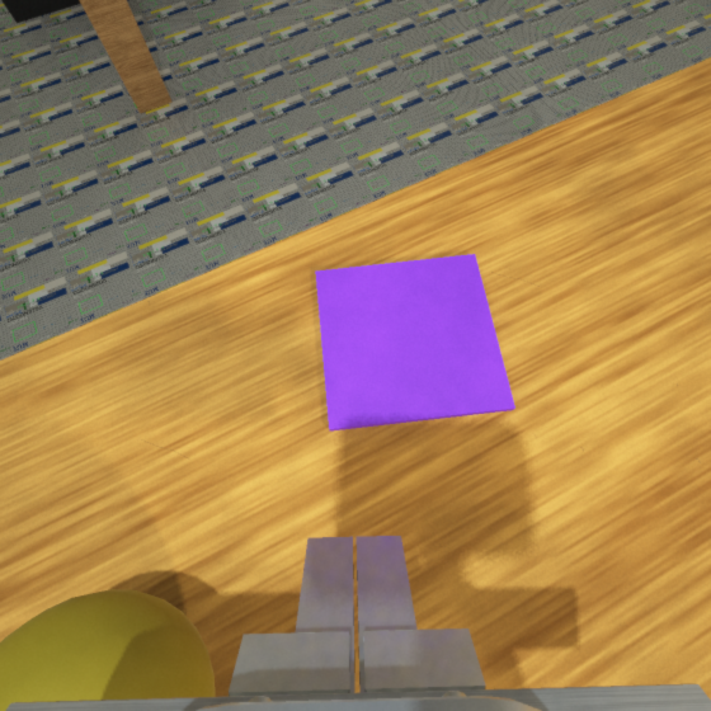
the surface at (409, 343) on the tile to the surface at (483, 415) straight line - 47 millimeters.
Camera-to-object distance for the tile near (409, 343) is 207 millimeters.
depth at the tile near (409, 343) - 207 millimeters.
